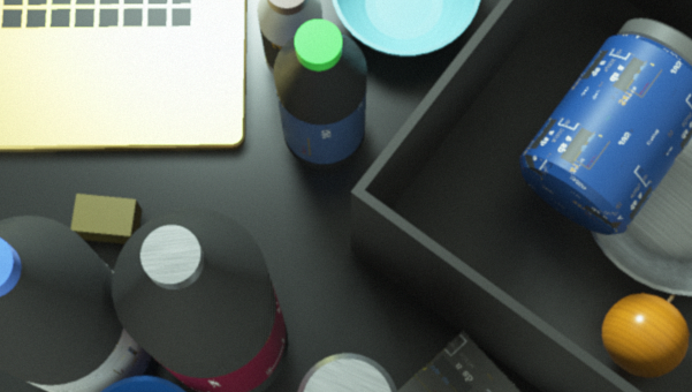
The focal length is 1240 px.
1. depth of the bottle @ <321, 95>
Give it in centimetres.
81.9 centimetres
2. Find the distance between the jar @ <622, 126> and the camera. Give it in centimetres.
83.1 centimetres
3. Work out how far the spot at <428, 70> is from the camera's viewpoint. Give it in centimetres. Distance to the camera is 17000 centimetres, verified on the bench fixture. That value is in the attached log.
It looks closer to 97.7 centimetres, so I'd double-check that 17000 centimetres.
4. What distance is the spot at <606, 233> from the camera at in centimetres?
87.1 centimetres
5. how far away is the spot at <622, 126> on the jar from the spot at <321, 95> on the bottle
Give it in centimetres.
20.2 centimetres
